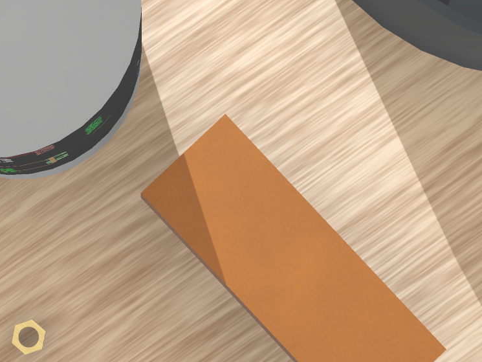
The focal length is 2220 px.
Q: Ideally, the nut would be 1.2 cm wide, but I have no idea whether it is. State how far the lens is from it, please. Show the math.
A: Physical size ≈ 1.1 cm
Opposite edges: (11, 342), (45, 331)
Size in the image = √((45 - 11)² + (342 - 331)²) = 36 px
Depth = focal length × physical size / size in the image = 2220 × 1.1 / 36 = 67.8 cm
